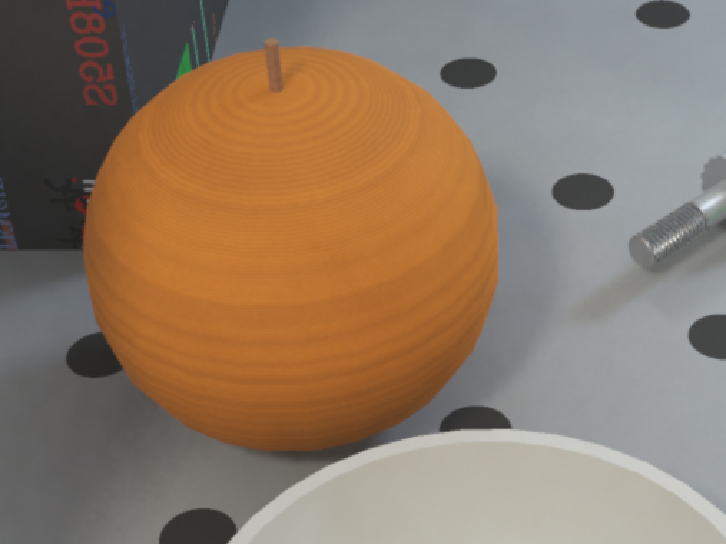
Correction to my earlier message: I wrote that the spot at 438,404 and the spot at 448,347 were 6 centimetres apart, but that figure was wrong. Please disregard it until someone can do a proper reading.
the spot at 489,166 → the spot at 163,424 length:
11 centimetres.
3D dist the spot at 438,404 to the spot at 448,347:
4 centimetres.
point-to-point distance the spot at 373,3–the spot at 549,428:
18 centimetres.
